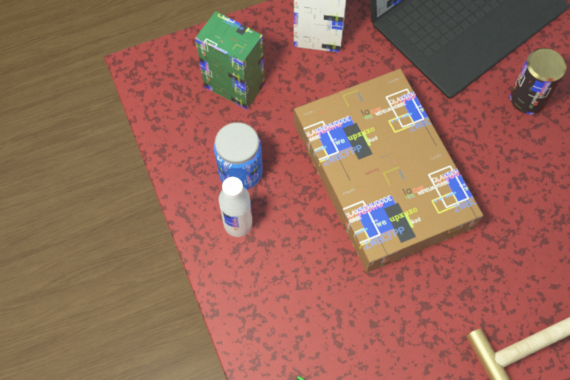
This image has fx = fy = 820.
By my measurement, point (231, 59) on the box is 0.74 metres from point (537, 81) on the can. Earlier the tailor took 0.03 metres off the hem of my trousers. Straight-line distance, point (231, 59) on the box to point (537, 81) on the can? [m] 0.74 metres
